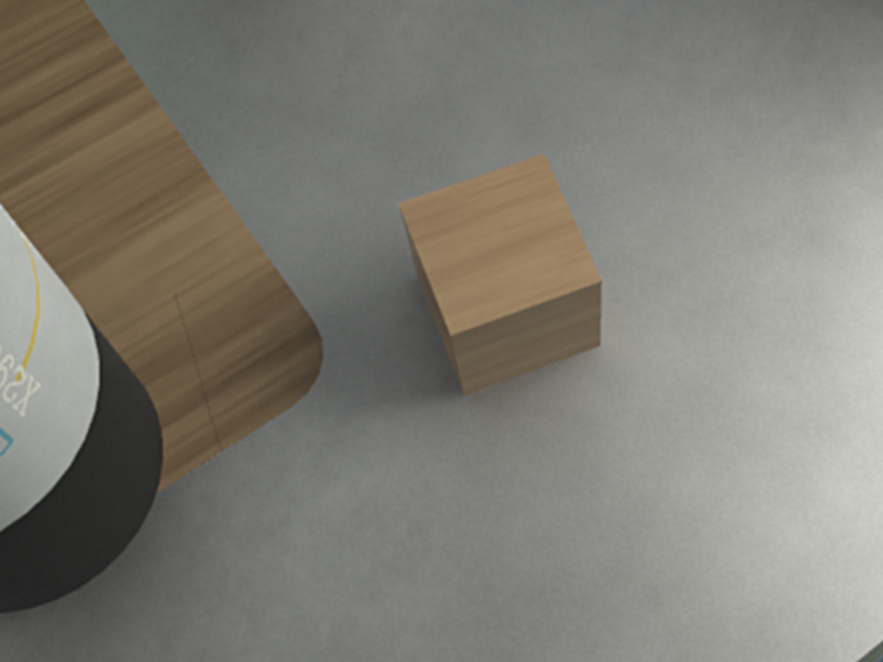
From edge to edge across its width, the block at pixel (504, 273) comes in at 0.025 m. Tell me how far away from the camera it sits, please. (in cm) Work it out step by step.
Real size = 2.5 cm (as stated)
Endpoints: (428, 301), (584, 243)
Size in pixels = √((584 - 428)² + (301 - 243)²) = 166 px
Focal length ≈ 1350 px
Distance from the camera = focal length · real size / size in pixels = 1350 · 2.5 / 166 = 20.3 cm
